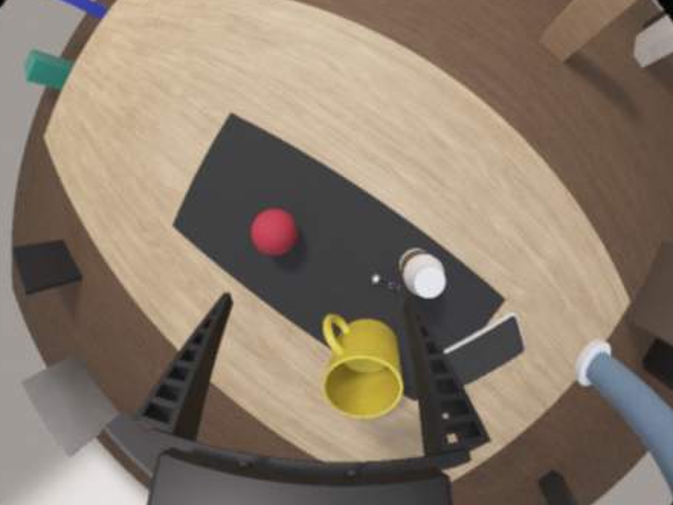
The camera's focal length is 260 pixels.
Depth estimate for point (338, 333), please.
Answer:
35.1cm.
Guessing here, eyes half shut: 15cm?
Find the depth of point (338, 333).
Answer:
35.1cm.
